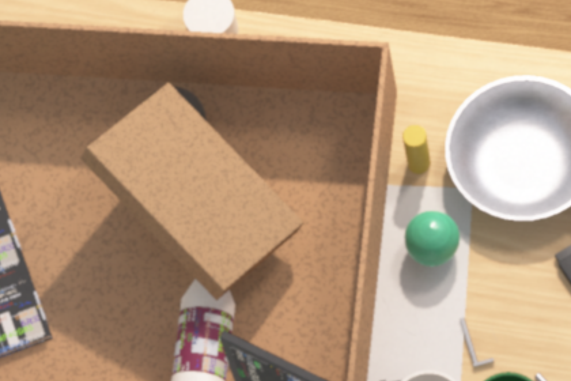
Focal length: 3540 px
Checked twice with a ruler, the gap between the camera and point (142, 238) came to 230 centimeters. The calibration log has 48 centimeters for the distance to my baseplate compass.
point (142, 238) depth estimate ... 230 centimeters
